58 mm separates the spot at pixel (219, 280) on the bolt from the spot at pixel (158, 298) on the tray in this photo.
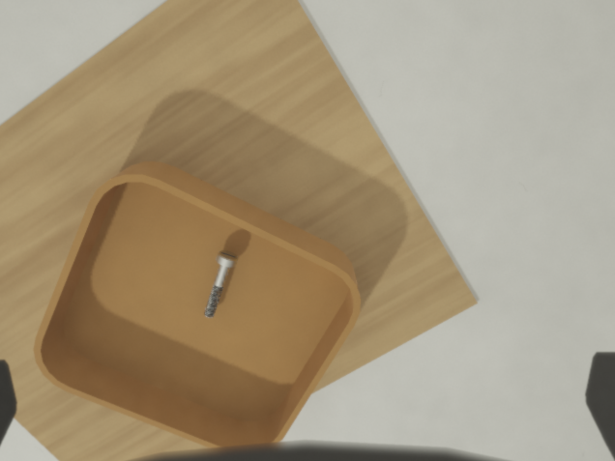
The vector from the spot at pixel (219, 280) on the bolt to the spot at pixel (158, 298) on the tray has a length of 58 mm.
